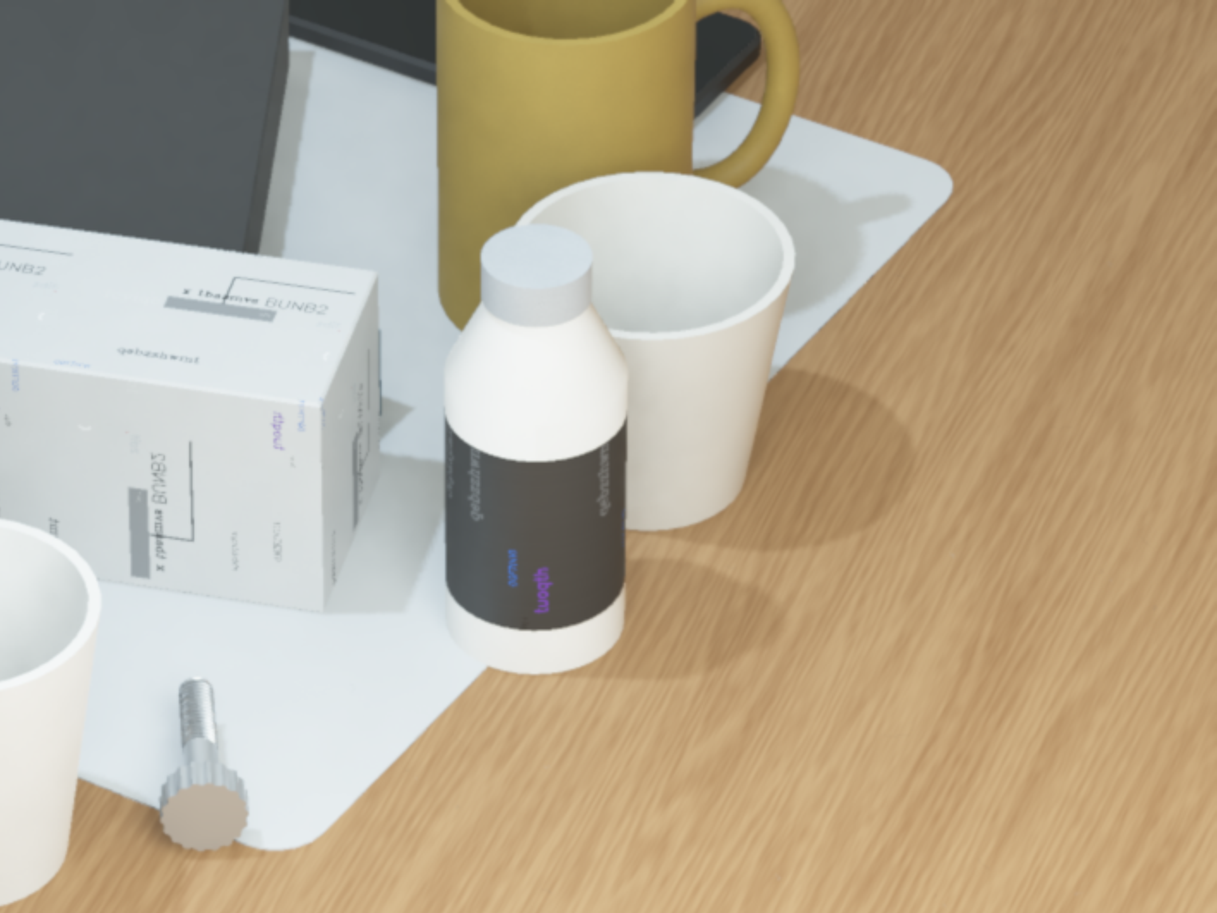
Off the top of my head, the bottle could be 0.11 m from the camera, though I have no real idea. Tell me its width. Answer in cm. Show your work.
Depth ≈ 207.4 cm
Edge pixels: (446, 448), (626, 448)
Size in the image = 626 - 446 = 180 px
Focal length ≈ 7590 px
Actual size = depth · size in the image / focal length = 207.4 · 180 / 7590 = 4.9 cm
